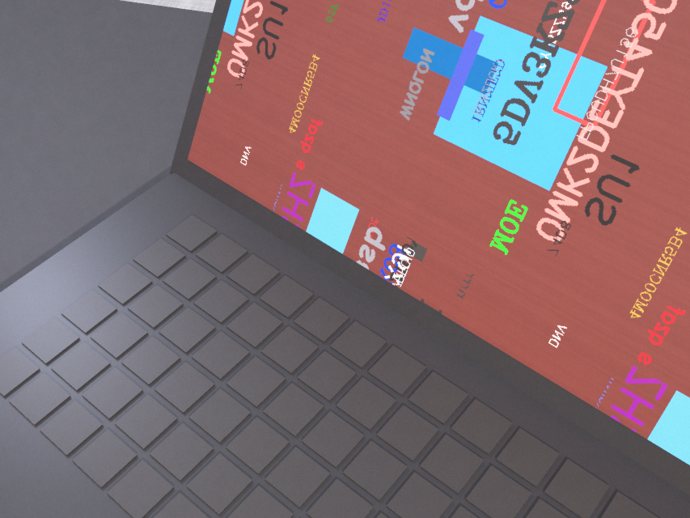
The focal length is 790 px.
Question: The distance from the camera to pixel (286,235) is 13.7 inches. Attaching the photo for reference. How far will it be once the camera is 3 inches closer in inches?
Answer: That would be 10.7 inches.

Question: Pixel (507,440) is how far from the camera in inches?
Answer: It's 11.2 inches away.

